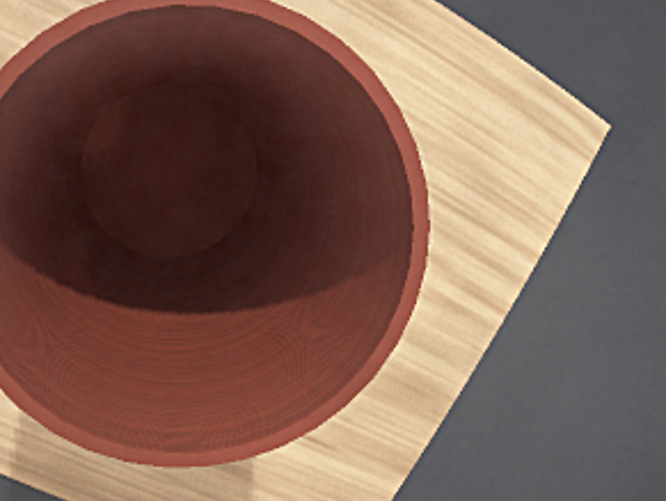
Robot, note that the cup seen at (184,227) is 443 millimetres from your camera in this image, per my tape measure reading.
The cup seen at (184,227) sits 443 millimetres from the camera.
